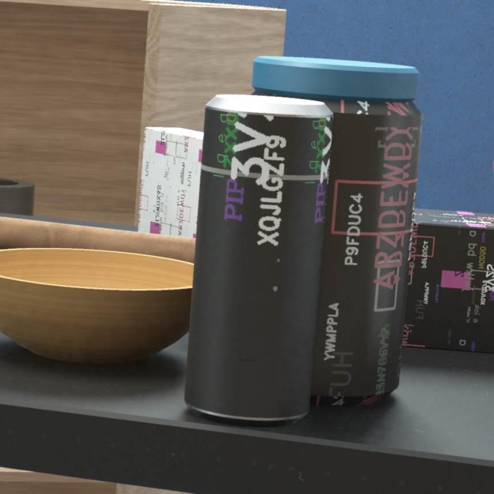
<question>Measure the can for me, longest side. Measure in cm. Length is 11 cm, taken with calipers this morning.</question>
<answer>11</answer>
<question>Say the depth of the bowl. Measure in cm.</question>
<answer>67.4</answer>
